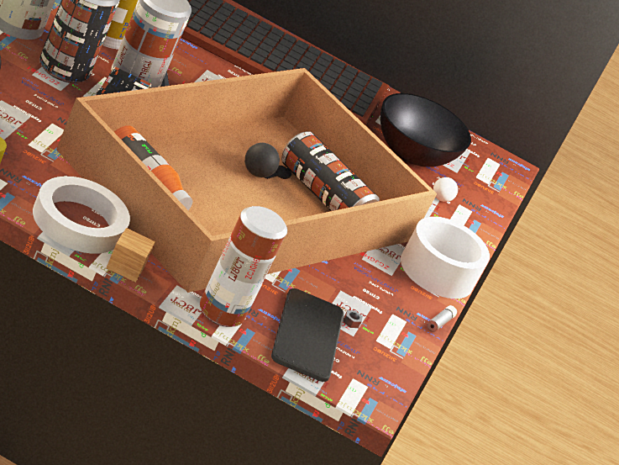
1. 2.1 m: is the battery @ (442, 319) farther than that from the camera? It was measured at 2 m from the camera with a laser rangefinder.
nope
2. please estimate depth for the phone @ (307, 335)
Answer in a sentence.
The camera sees the phone @ (307, 335) at a depth of 1.9 m.
